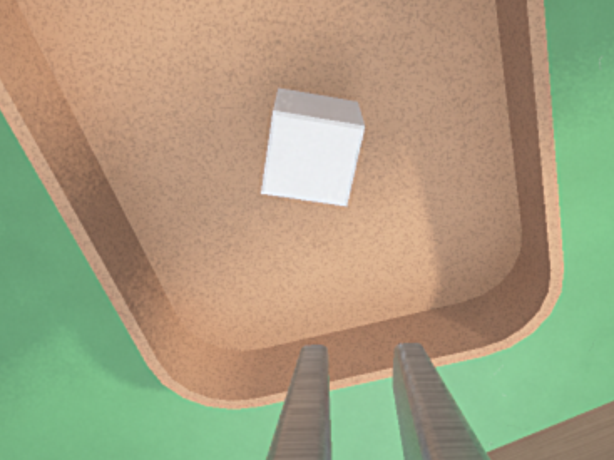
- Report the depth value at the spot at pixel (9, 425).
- 28.3 cm
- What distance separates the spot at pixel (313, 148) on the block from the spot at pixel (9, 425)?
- 23.4 cm
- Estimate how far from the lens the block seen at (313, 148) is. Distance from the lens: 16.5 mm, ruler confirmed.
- 16.5 mm can't be right. It looks like about 16.5 cm.
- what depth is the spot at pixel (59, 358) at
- 25.9 cm
